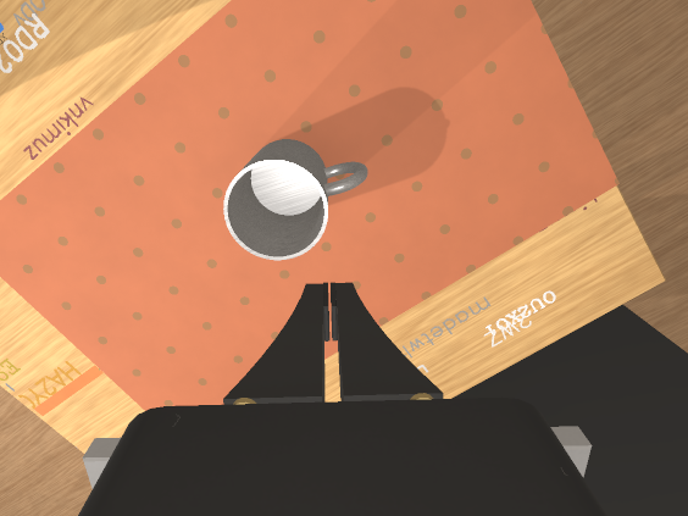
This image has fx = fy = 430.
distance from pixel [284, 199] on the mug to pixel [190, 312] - 17.3cm
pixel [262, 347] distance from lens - 49.7cm
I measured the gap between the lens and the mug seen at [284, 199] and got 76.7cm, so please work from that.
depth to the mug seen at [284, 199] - 76.7cm
